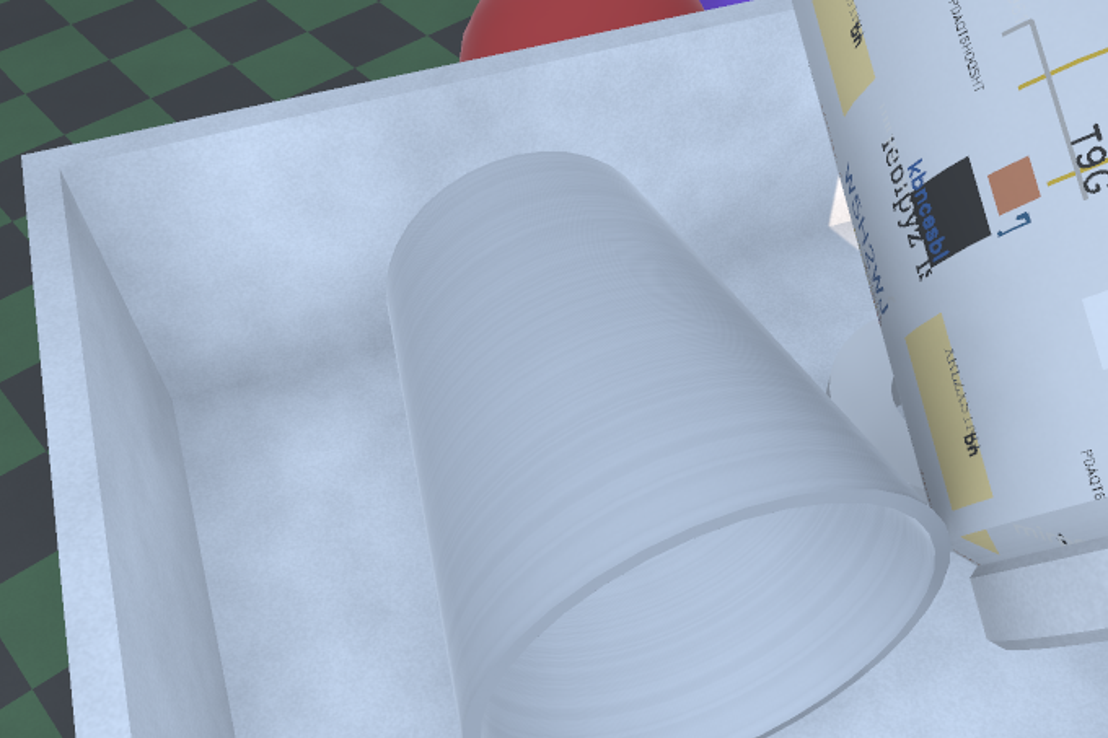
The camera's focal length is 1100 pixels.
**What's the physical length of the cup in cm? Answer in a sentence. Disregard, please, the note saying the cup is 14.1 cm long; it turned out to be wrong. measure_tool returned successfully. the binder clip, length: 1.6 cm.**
The true length of the cup, not its pixel size, is 12 cm.

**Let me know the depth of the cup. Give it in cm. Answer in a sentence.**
The range from the camera to the cup is 16.2 cm.

